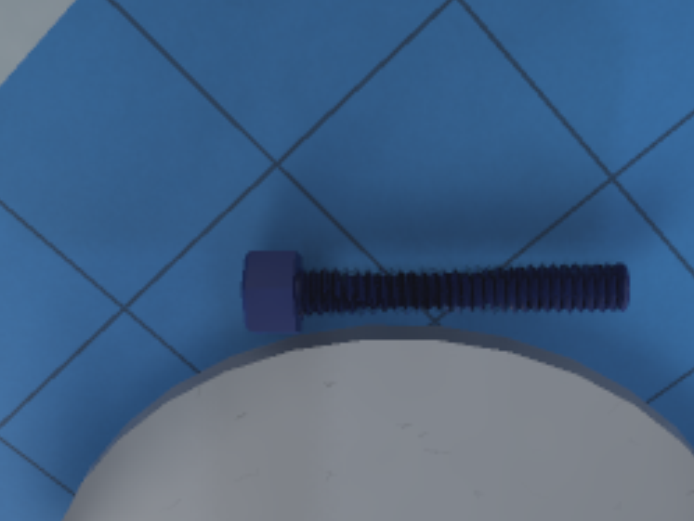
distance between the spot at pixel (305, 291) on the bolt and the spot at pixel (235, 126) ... 20 millimetres
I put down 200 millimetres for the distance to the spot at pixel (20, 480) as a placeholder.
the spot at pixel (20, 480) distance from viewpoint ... 125 millimetres
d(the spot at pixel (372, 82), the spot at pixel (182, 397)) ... 46 millimetres
